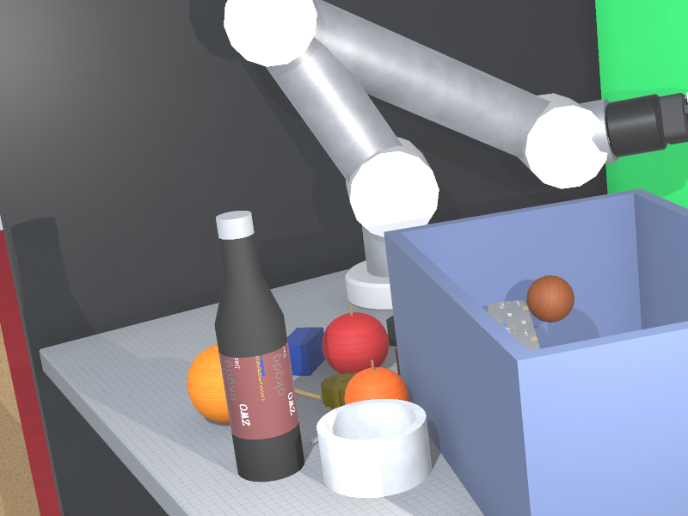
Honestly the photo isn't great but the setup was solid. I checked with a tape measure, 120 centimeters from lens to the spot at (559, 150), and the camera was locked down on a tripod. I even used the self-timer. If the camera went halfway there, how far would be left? 60 centimeters
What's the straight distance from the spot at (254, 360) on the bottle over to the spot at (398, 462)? 11.7 centimeters
